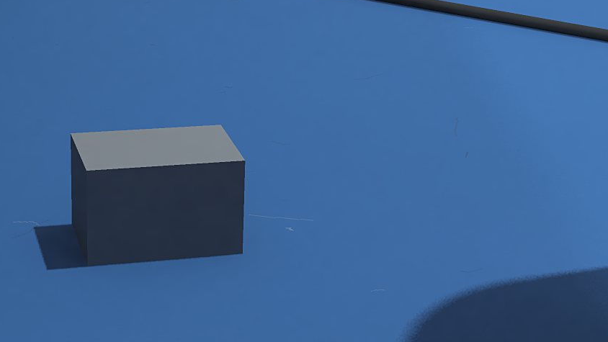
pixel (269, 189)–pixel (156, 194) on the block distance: 0.043 m
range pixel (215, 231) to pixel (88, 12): 0.163 m
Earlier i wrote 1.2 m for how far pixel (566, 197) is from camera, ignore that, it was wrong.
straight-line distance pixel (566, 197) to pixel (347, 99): 0.071 m
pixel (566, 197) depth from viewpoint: 0.324 m
